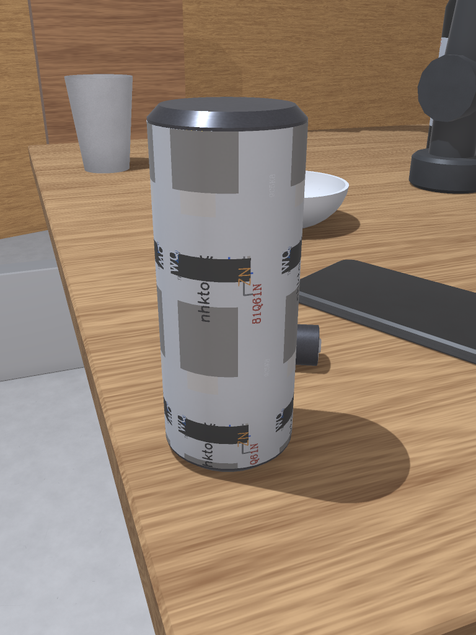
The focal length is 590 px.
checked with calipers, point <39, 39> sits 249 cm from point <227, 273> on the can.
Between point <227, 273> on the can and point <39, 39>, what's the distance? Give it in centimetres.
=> 249 cm
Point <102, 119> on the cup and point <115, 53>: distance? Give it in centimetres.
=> 188.3 cm
